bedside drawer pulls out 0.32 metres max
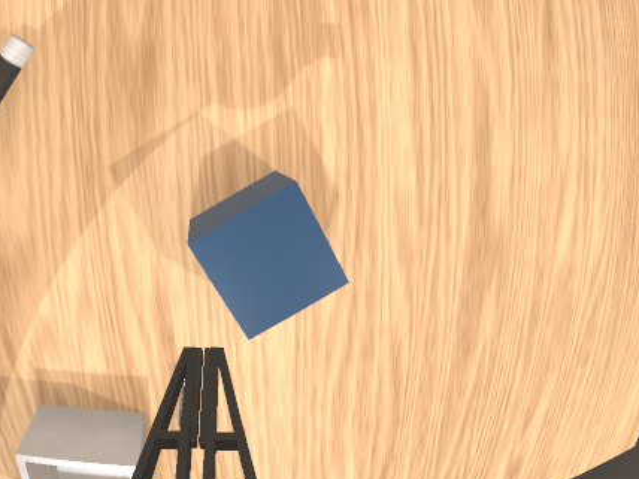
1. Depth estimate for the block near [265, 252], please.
about 0.22 metres
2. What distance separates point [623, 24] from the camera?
about 0.32 metres
